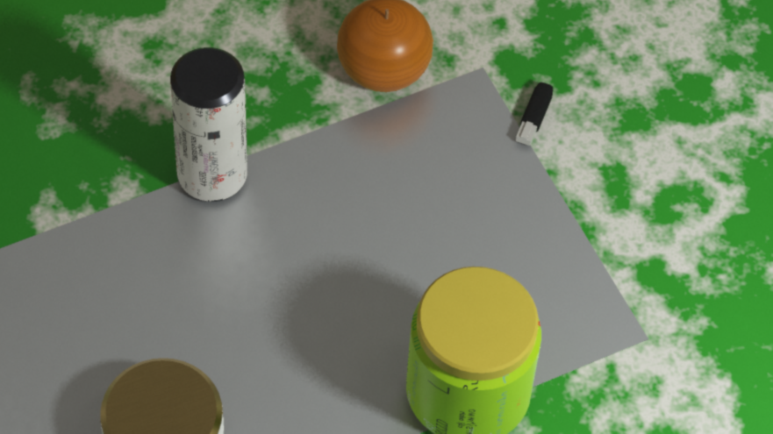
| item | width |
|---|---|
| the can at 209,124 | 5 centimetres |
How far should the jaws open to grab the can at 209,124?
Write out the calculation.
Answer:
Real span ≈ 5.0 cm (as stated)
There's nothing to calculate: the width is 5.0 cm.
